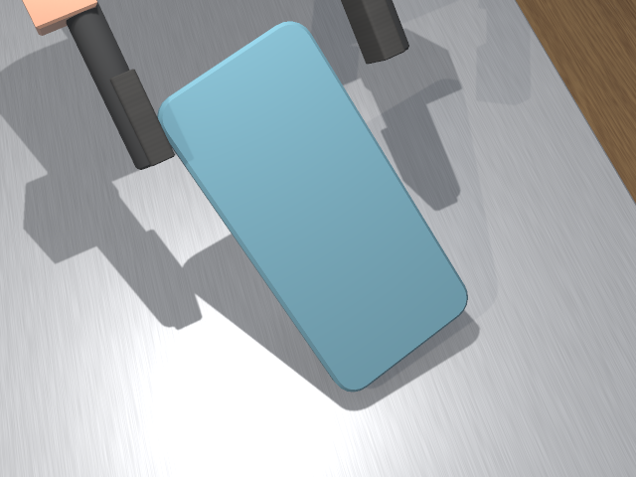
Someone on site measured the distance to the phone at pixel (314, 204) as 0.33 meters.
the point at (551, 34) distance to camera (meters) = 1.313
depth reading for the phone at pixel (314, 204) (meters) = 0.33
